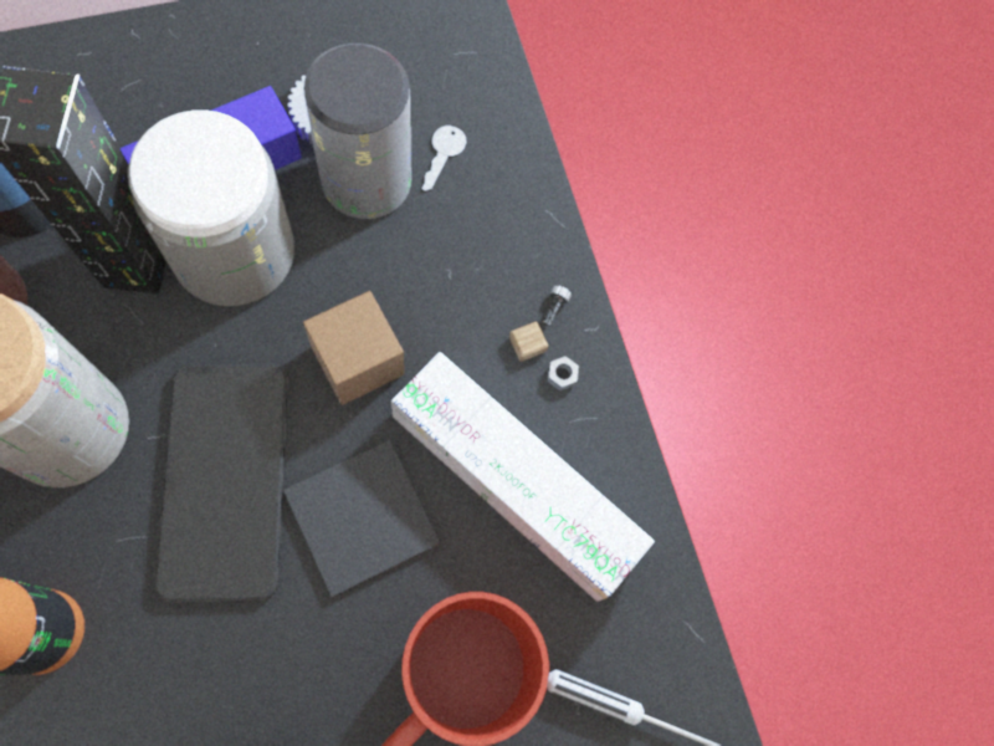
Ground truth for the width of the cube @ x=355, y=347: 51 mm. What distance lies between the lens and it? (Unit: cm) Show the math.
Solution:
Physical size = 5.1 cm (given)
Edges: (320, 364), (390, 329)
Size in the image = √((390 − 320)² + (364 − 329)²) = 78 px
Focal length ≈ 930 px
Distance from the camera = focal length × physical size / size in the image = 930 × 5.1 / 78 = 60.8 cm
